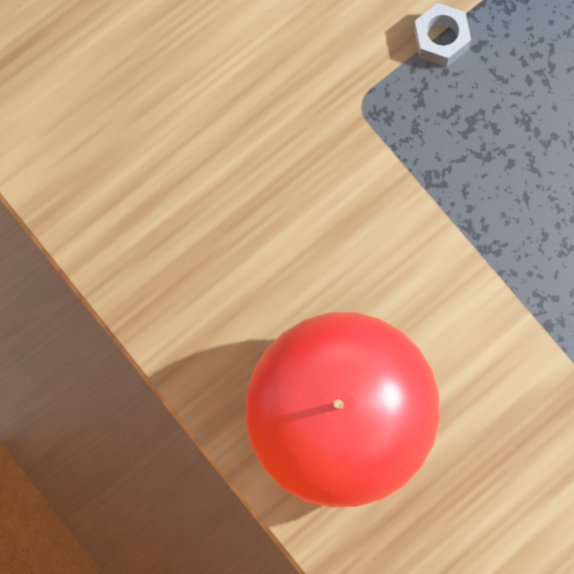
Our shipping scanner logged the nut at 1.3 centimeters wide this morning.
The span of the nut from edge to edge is 1.3 centimeters.
